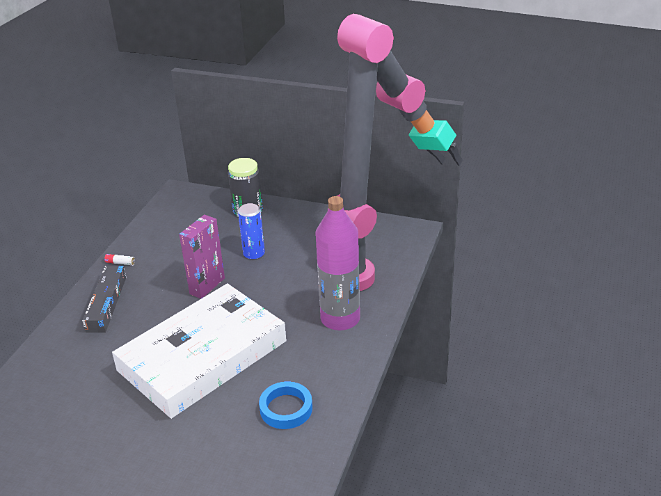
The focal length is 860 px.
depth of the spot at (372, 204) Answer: 2.39 meters.
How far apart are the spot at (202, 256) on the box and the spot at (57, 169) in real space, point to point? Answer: Somewhere around 2.15 meters.
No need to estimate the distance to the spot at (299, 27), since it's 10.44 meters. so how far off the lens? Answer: It's 10.44 meters away.
